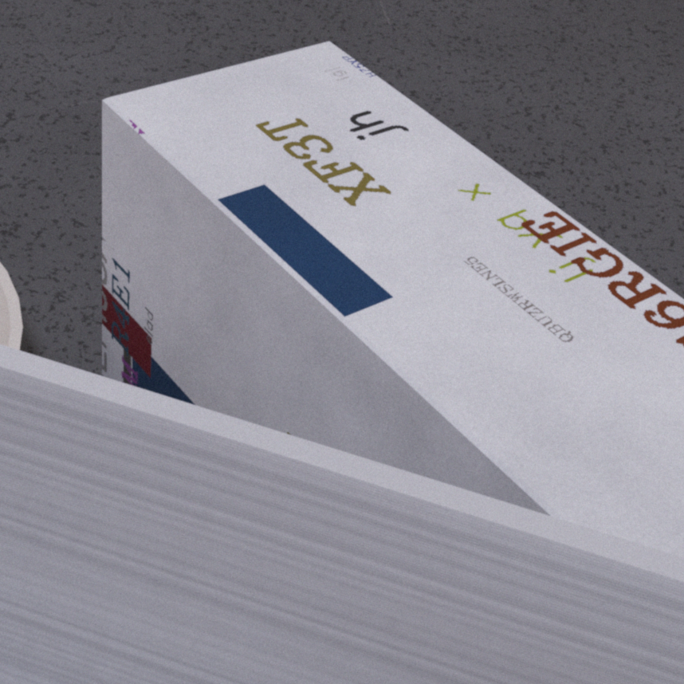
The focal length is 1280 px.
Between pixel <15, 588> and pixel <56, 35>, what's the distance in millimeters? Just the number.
342
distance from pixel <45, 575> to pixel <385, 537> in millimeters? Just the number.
69
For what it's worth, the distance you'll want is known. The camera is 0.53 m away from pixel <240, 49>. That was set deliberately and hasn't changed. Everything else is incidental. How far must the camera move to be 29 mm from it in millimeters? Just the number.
501
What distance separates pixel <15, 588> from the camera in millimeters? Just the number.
232
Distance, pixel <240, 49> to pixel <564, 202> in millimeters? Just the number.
154
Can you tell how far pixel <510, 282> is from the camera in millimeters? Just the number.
258
